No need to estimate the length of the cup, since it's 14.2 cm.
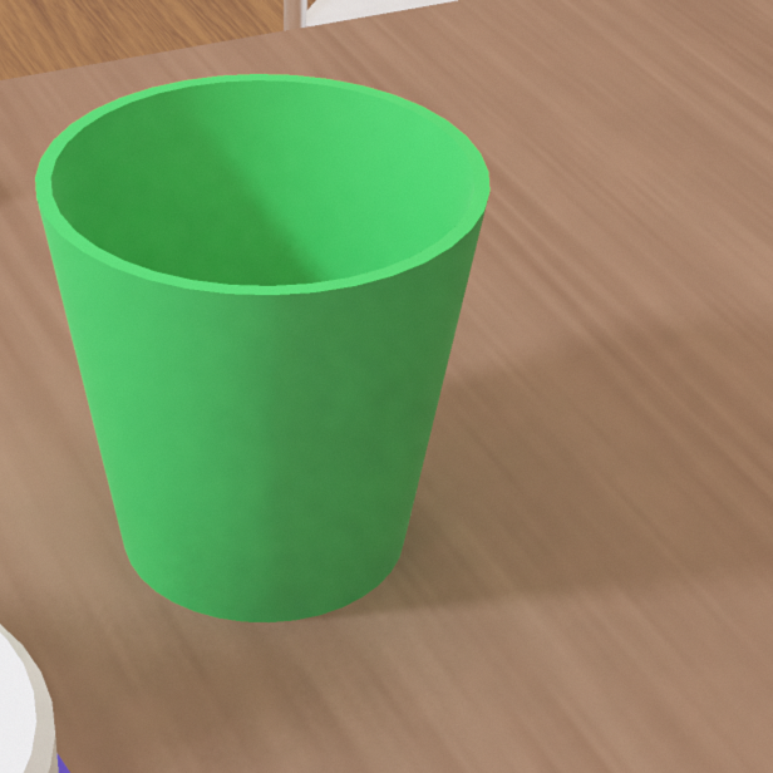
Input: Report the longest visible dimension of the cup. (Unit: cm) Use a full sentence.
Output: The span of the cup along its longest direction is 14.2 centimeters.
